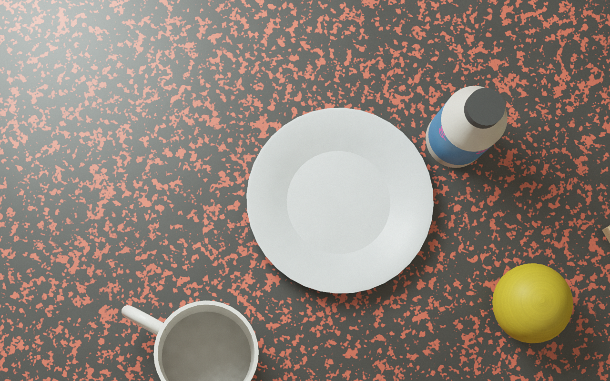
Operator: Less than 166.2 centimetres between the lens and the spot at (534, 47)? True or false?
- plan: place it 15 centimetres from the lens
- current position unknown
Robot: true
